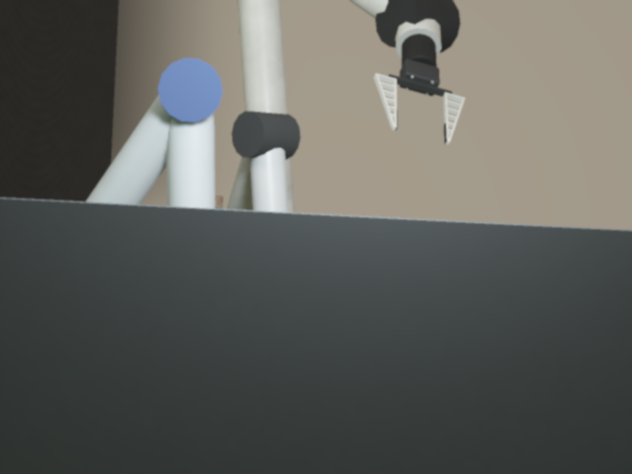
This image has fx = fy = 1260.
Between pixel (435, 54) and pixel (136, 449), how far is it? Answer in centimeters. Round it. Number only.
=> 111
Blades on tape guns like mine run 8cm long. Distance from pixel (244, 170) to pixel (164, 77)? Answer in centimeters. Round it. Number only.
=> 29
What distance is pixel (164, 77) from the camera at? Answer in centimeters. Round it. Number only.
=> 166
